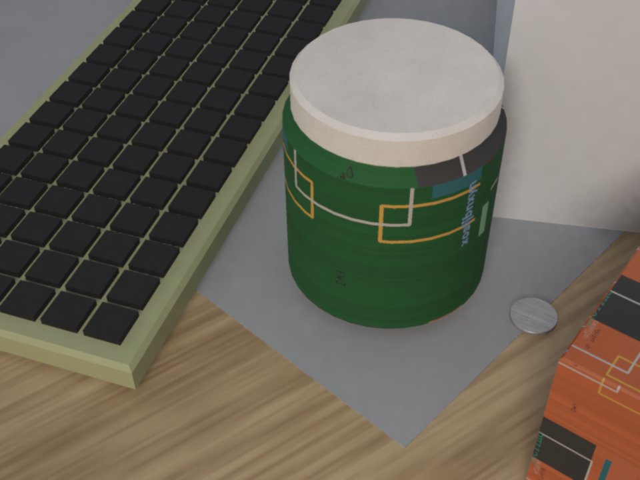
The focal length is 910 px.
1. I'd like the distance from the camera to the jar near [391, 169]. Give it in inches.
around 12.5 in
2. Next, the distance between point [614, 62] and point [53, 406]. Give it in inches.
around 10.1 in
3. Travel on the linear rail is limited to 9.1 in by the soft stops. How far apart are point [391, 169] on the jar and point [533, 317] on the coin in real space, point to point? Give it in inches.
around 4.1 in
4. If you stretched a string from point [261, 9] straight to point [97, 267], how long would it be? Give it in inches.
around 8.6 in
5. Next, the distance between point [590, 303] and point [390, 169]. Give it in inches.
around 4.9 in
